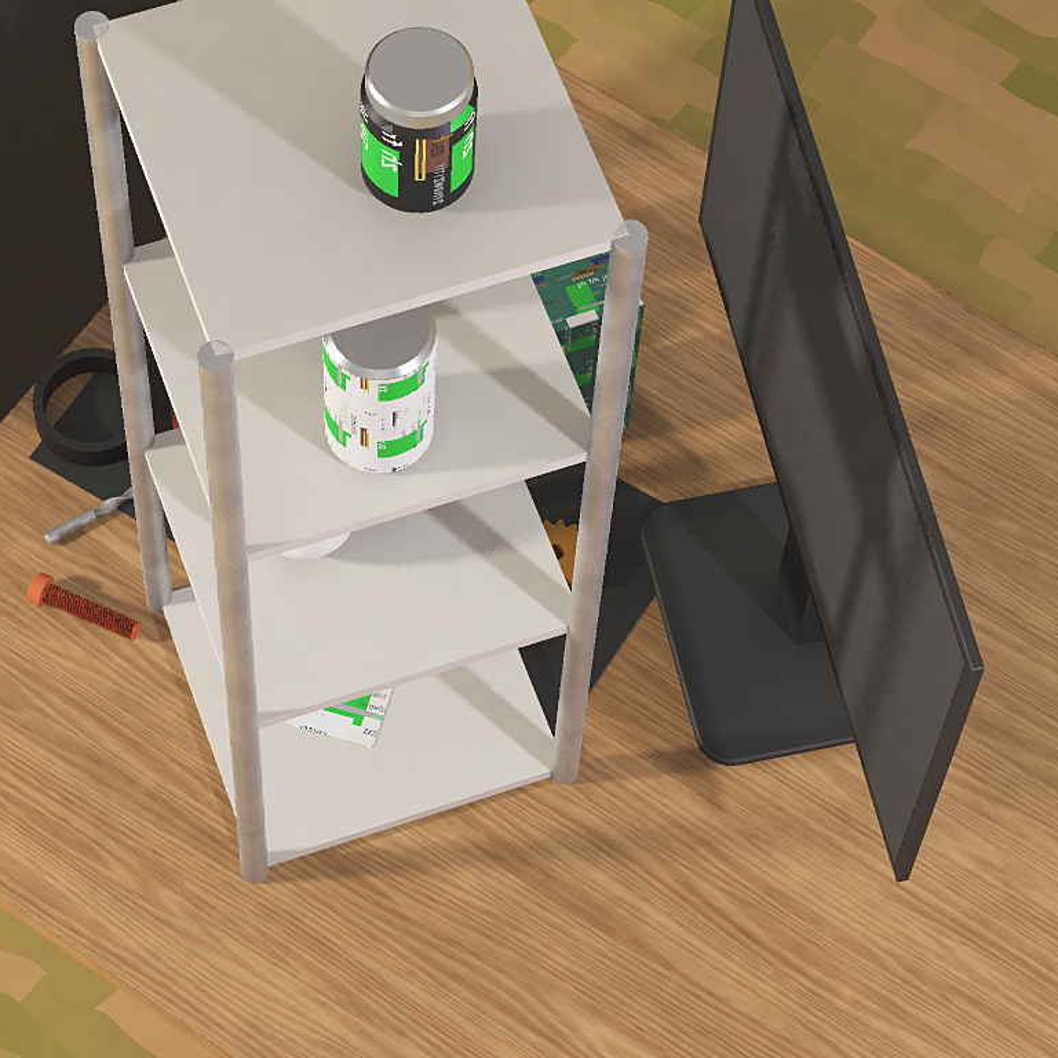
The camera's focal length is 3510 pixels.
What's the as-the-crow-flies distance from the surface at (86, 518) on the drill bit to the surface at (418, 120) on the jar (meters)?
around 0.87 m
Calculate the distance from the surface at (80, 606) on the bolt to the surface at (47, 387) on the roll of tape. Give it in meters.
around 0.19 m
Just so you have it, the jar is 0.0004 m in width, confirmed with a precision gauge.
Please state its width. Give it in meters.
It looks closer to 0.06 m, so I'd double-check that 0.0004 m.
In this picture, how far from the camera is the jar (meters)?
around 1.85 m
